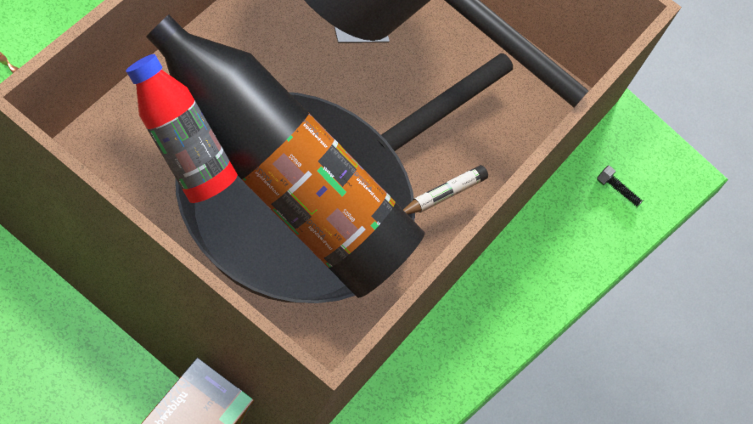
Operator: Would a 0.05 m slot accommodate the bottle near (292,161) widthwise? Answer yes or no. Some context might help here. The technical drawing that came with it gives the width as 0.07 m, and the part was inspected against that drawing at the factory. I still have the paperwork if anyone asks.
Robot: no
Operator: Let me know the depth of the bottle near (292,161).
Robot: approximately 1.3 m
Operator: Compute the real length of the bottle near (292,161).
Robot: approximately 0.25 m
